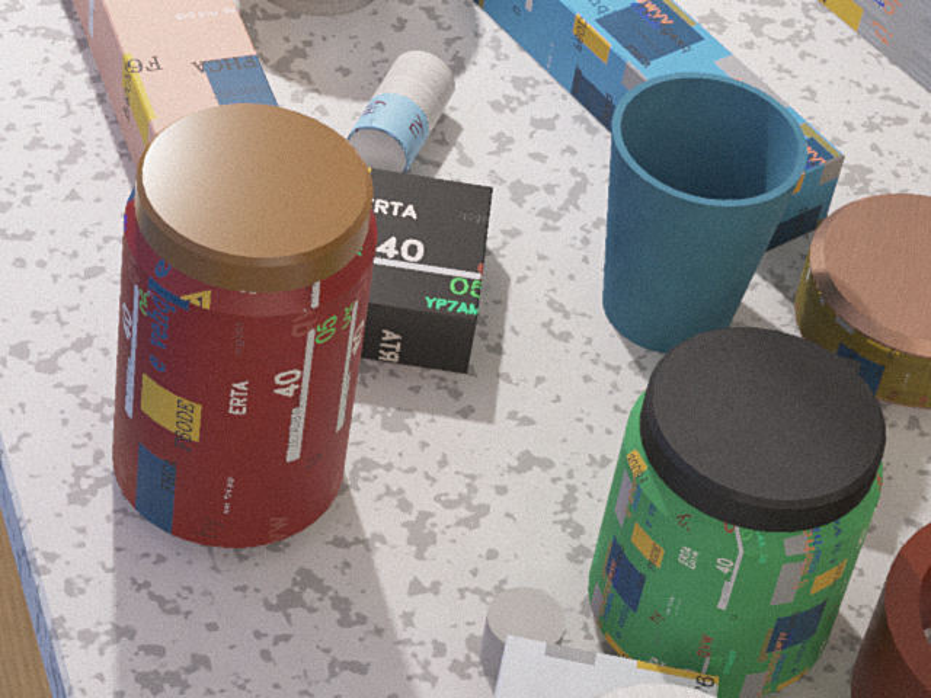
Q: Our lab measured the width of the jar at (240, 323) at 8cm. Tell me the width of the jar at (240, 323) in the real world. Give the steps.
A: Actual span = 8.0 cm (as stated)
Answer: 8.0 cm
